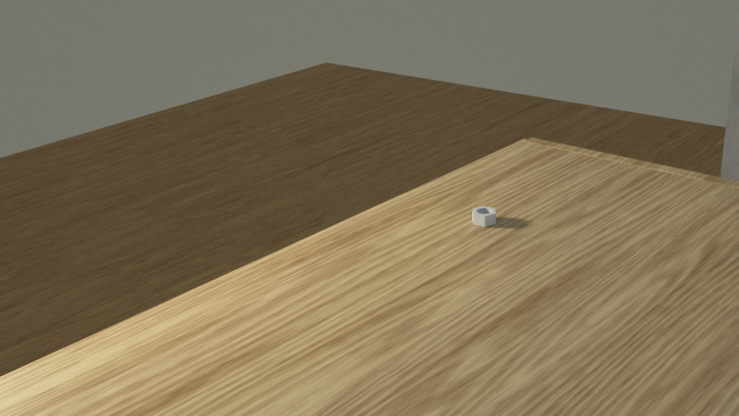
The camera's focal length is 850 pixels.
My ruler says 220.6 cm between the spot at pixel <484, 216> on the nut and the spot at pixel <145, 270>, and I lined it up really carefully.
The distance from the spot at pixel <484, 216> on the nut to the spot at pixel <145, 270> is 220.6 cm.
